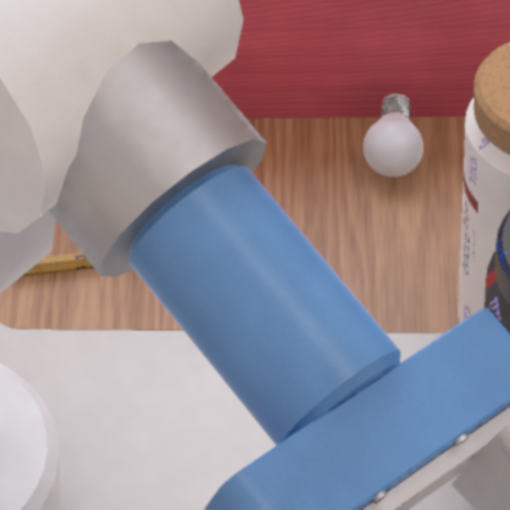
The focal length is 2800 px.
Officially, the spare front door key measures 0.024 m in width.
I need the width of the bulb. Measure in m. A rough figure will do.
0.02 m
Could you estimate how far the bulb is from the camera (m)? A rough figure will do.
1.15 m
